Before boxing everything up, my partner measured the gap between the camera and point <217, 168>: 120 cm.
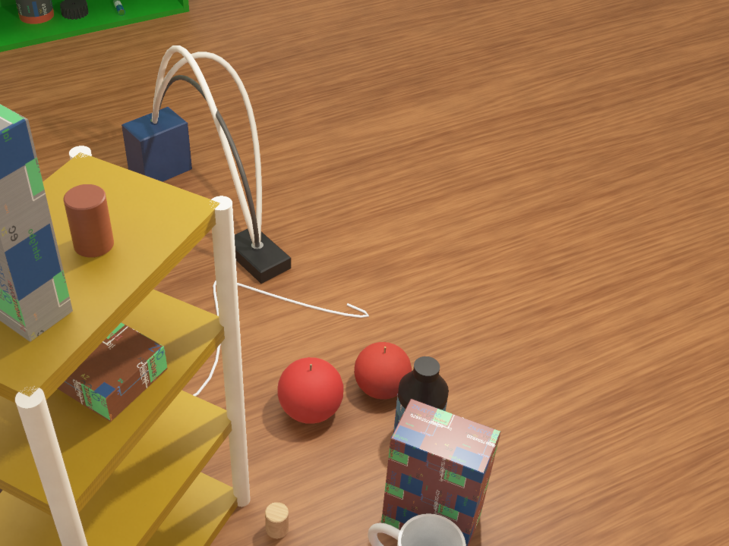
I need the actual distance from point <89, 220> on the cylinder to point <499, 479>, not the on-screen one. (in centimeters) 49
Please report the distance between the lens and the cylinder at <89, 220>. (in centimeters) 54.2
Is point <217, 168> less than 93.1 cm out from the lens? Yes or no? no
